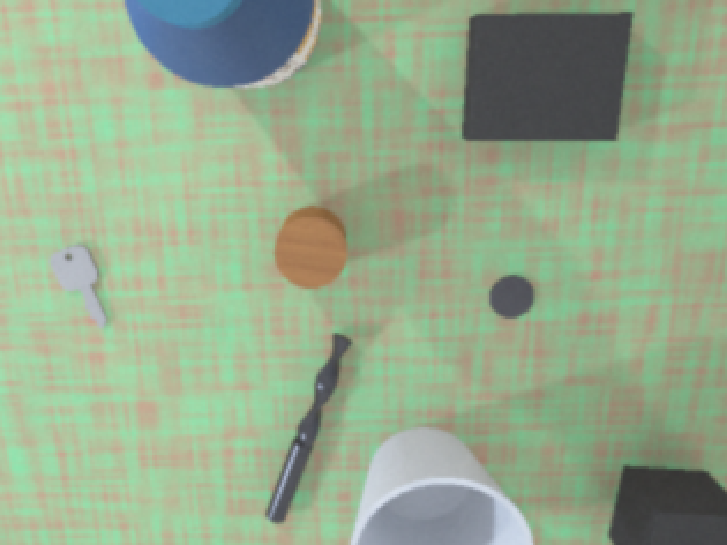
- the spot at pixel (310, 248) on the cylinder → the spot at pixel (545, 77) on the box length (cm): 13
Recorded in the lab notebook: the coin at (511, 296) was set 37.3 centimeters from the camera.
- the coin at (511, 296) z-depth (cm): 37.3
